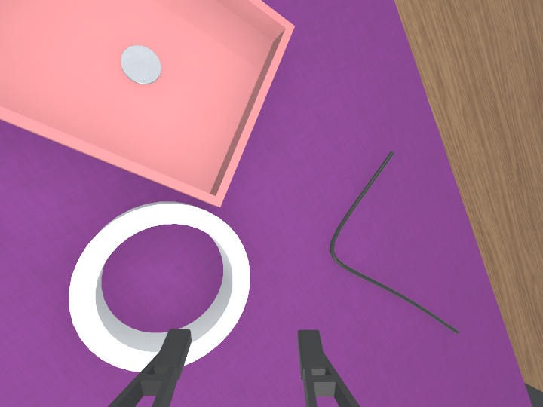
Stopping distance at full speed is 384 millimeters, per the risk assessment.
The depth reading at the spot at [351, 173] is 248 millimeters.
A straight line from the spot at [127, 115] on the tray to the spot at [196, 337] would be 143 millimeters long.
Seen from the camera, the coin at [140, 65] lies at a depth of 172 millimeters.
